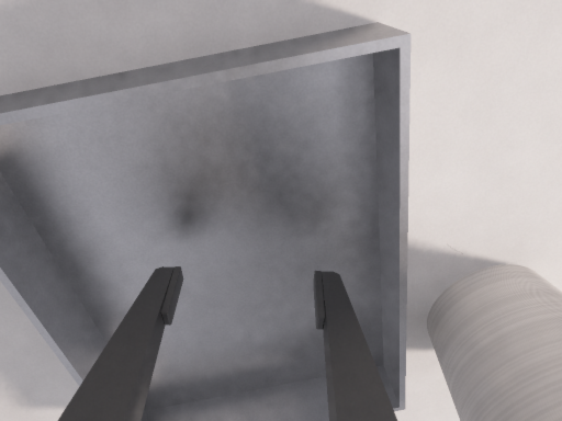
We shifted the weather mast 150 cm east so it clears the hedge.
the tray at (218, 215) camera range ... 14 cm.
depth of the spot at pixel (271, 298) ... 17 cm.
